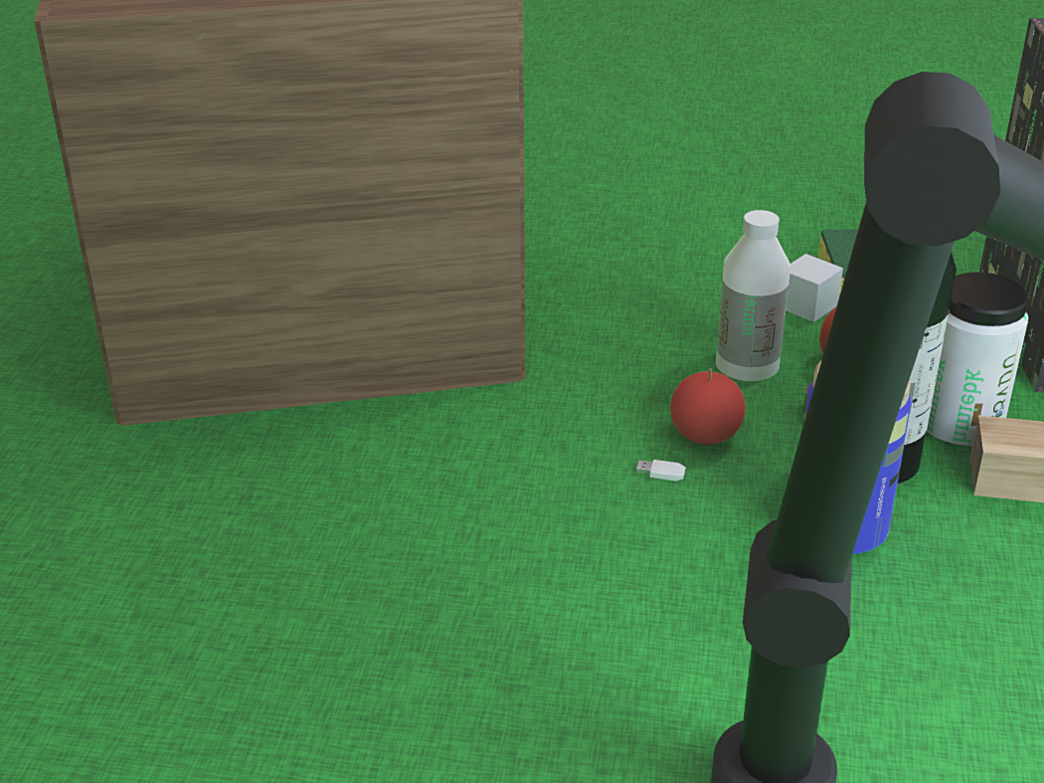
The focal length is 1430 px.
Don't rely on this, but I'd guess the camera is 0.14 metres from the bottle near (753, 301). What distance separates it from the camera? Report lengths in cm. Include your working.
Physical size ~ 15.7 cm
Edges: (745, 380), (762, 211)
Apparent size = sqrt((762 - 745)**2 + (380 - 211)**2) = 170 px
Depth = focal length * physical size / apparent size = 1430 * 15.7 / 170 = 132.1 cm
